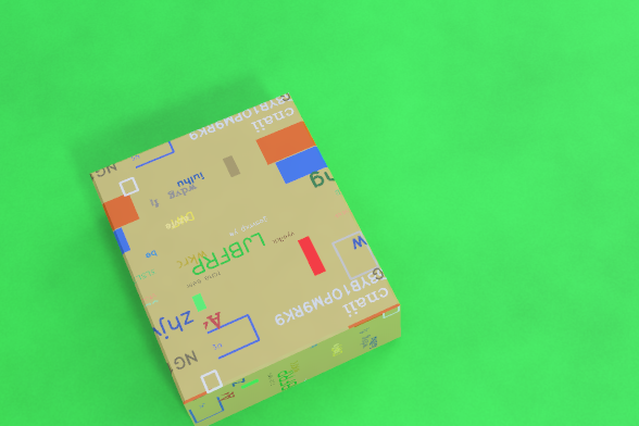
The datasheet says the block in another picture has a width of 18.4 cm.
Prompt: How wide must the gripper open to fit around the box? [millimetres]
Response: About 70 mm

